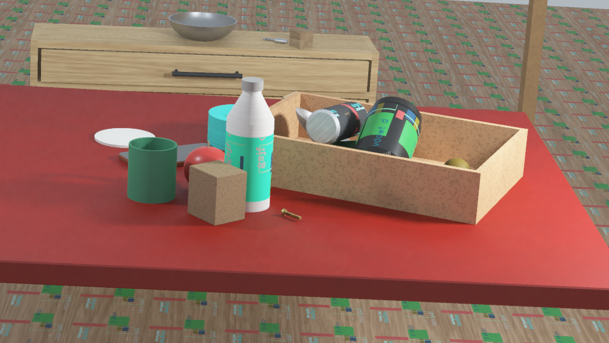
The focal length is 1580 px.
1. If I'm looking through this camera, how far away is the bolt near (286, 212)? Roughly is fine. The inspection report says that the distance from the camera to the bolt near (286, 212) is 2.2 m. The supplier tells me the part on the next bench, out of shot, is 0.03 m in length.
It's 2.2 m, as stated.
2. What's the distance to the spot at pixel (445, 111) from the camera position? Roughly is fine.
It's 2.8 m away.
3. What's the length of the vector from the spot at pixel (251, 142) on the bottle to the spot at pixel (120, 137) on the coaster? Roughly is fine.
I get 0.4 m.
